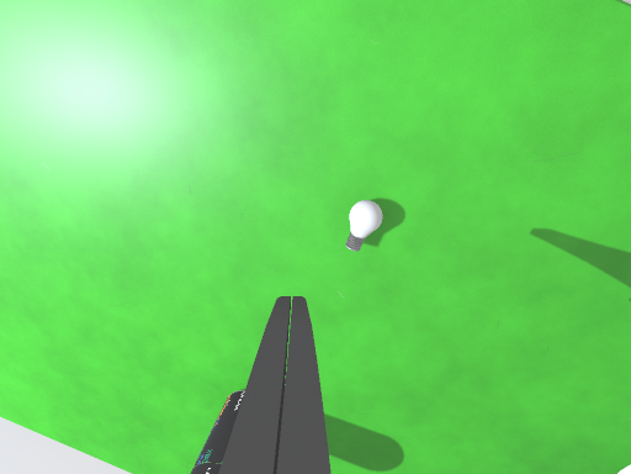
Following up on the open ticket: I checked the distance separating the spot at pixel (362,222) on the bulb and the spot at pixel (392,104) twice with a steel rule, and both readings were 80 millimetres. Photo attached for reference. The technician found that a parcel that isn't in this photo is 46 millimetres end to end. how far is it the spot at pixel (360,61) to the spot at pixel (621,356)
I get 299 millimetres.
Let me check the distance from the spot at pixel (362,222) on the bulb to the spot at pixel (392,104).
The answer is 80 millimetres.
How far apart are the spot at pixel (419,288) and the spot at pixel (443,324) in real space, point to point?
39 millimetres
